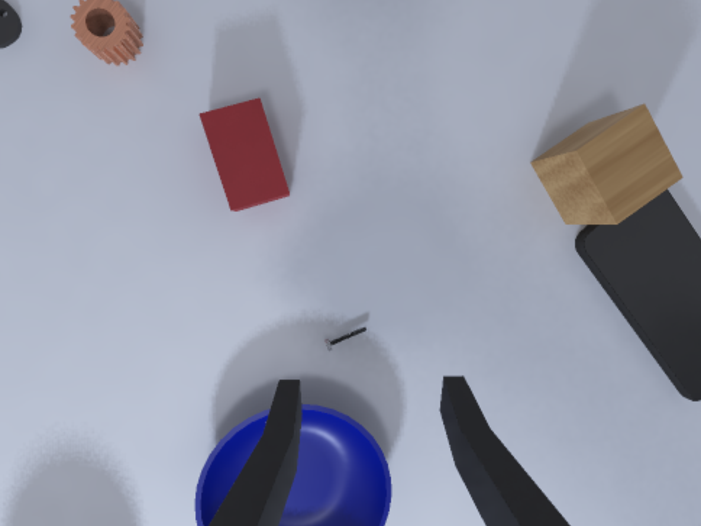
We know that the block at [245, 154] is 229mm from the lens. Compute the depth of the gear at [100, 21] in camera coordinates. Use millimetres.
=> ~229 mm.
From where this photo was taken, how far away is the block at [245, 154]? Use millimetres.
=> 229 mm.
